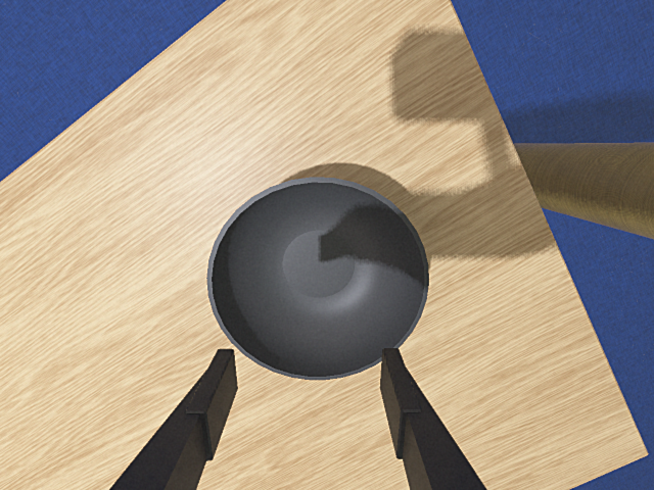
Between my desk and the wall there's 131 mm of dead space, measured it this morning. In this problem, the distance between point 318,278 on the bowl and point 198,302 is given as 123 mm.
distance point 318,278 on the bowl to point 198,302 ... 123 mm
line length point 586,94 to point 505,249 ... 1063 mm
